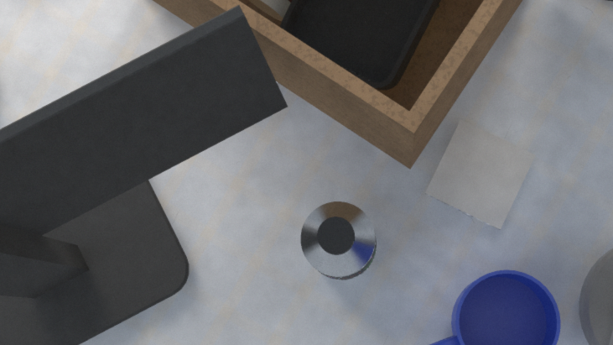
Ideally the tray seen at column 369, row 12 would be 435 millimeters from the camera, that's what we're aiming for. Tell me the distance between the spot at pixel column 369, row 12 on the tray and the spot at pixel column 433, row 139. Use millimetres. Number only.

131

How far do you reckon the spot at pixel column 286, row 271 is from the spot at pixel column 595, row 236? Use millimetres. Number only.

277

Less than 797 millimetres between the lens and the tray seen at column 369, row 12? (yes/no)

No

